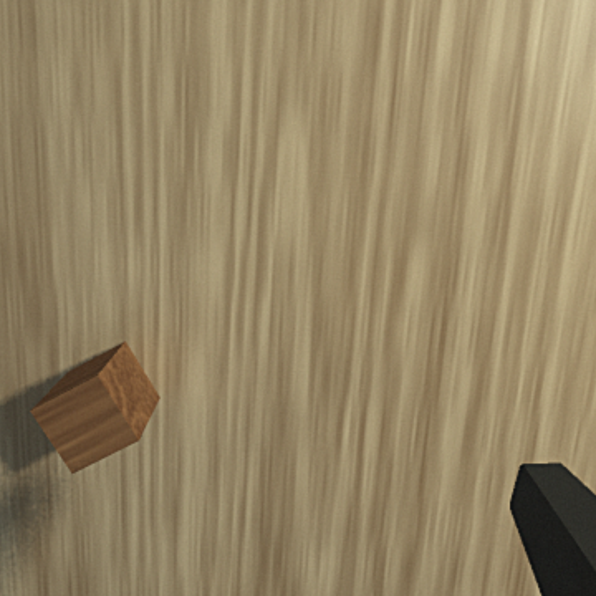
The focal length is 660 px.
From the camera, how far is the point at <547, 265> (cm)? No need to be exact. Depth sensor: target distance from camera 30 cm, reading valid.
30 cm
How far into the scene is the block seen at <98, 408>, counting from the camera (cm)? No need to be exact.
Approx. 26 cm
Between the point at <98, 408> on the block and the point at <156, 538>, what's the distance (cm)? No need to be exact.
Approx. 10 cm
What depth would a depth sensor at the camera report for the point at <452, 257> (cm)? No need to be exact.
Approx. 30 cm
